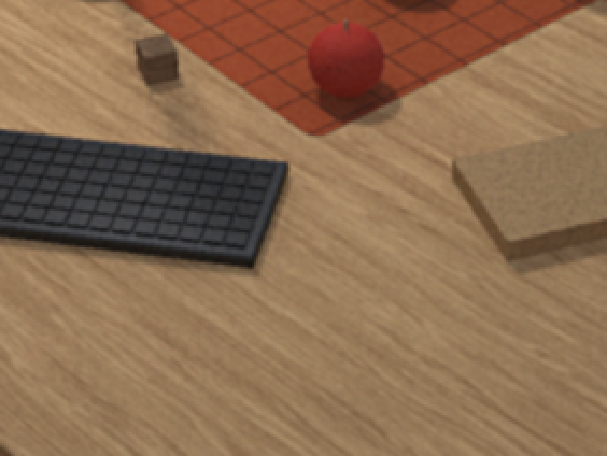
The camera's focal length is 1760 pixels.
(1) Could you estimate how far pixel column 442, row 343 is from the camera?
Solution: ~1.35 m.
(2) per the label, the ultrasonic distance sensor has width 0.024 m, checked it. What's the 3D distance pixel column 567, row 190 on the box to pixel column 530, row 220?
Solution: ~0.05 m.
